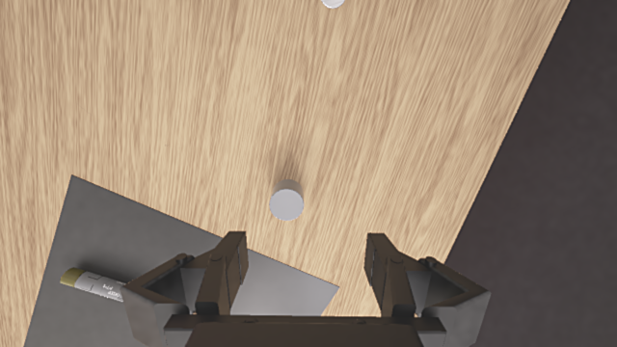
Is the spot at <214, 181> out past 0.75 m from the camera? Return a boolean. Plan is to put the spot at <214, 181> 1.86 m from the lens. False
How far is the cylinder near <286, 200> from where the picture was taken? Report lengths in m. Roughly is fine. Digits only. 0.21
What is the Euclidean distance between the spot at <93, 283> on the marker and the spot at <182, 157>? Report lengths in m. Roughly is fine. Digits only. 0.17
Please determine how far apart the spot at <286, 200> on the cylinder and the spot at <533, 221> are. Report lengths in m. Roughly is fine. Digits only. 0.39
